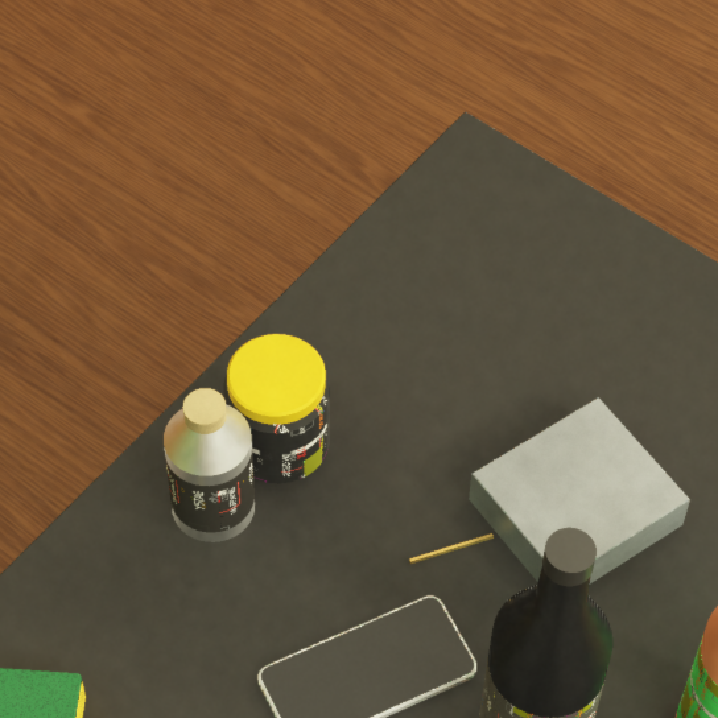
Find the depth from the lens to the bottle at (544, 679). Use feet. I'd estimate 4.2 feet.
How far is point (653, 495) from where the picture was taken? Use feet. 5 feet.
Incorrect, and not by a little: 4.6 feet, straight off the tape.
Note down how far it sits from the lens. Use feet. It's 4.6 feet away.
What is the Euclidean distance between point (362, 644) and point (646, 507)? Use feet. It comes to 0.7 feet.
